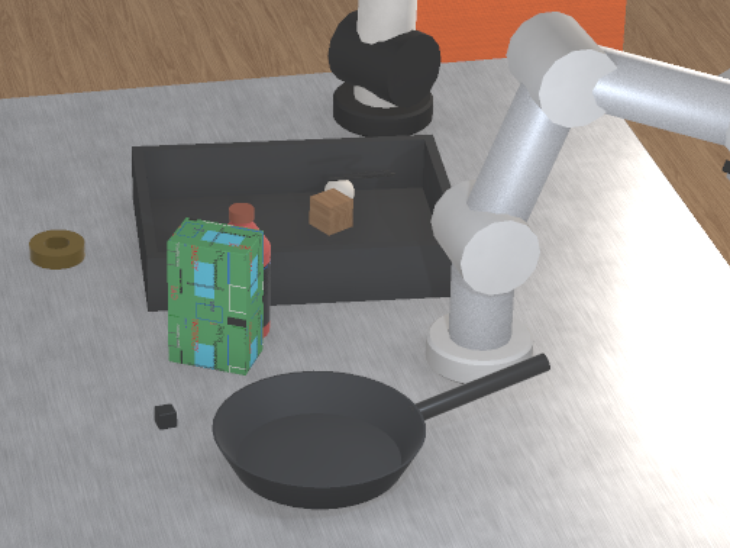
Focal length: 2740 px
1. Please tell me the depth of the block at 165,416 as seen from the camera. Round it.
Roughly 10 ft.
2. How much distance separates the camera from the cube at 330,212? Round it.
Roughly 12 ft.
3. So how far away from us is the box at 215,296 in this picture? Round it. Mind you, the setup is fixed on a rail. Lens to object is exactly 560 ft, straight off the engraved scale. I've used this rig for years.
Roughly 11 ft. The 560 ft figure must have the wrong number or unit.
